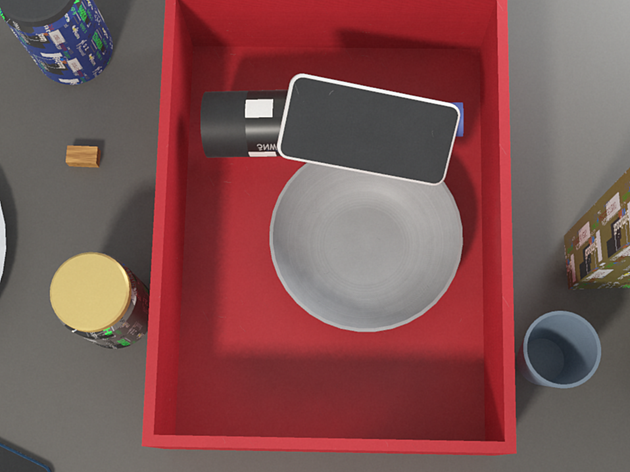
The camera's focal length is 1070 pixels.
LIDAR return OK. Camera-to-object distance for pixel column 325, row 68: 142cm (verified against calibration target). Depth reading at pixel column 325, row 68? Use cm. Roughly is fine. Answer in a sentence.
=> The distance between the lens and pixel column 325, row 68 is 142cm.
